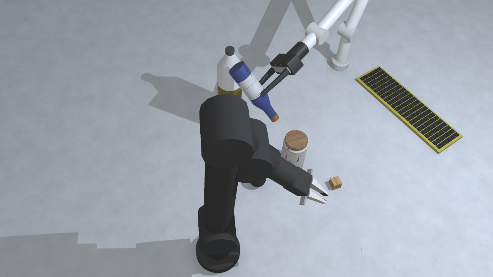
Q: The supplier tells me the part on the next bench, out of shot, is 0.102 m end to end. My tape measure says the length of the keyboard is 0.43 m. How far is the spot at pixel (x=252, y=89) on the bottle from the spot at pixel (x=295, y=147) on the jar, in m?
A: Between the spot at pixel (x=252, y=89) on the bottle and the spot at pixel (x=295, y=147) on the jar, the distance is 0.23 meters.
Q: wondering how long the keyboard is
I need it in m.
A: The overall length of the keyboard works out to 0.43 meters.
